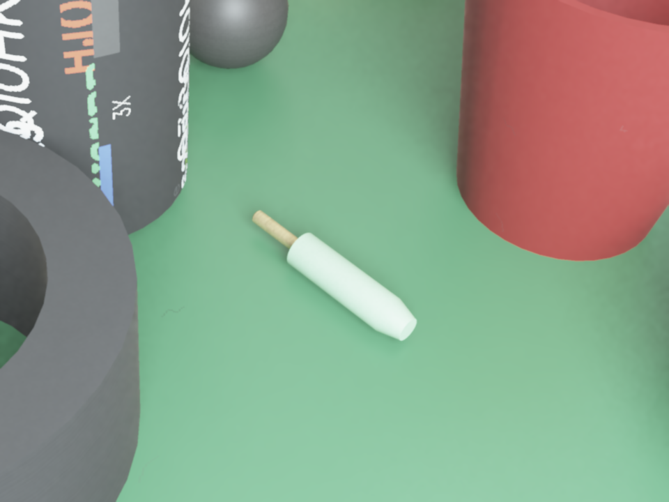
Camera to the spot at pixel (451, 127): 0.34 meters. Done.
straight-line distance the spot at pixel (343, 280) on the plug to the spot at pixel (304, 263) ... 0.012 meters
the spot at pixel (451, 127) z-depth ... 0.34 meters
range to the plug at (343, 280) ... 0.275 meters
